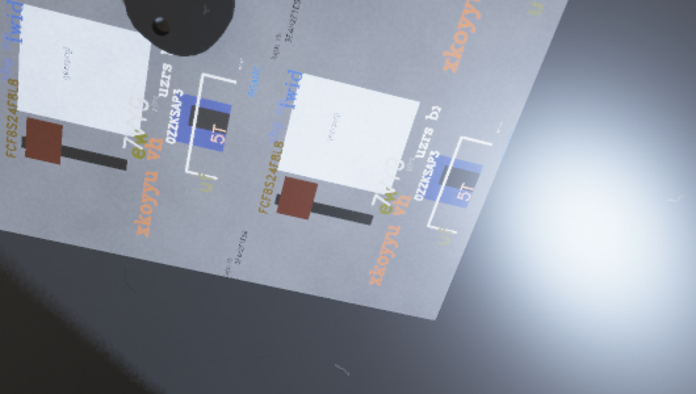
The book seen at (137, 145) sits 6 inches from the camera.
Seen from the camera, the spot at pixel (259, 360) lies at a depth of 9 inches.
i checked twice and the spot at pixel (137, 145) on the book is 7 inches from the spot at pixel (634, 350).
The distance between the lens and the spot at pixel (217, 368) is 9 inches.
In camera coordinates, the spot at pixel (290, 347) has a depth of 9 inches.
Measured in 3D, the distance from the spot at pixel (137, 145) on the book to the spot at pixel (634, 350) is 7 inches.
